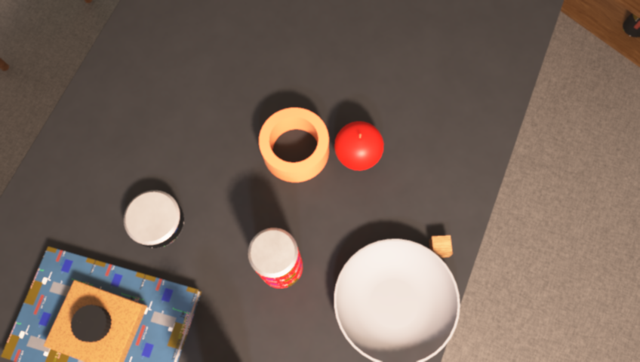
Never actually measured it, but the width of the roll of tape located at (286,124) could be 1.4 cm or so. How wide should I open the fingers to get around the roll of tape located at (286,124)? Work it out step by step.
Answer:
Depth ≈ 86.8 cm
Endpoints: (259, 148), (328, 141)
Apparent size = √((328 - 259)² + (148 - 141)²) = 69 px
Focal length ≈ 570 px
Real size = depth · apparent size / focal length = 86.8 · 69 / 570 = 10.5 cm
